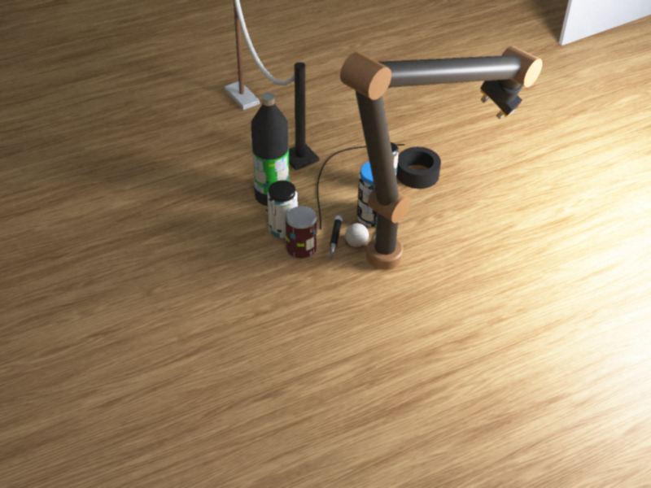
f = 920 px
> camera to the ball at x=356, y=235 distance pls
2.2 metres
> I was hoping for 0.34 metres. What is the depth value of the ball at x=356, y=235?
2.2 metres
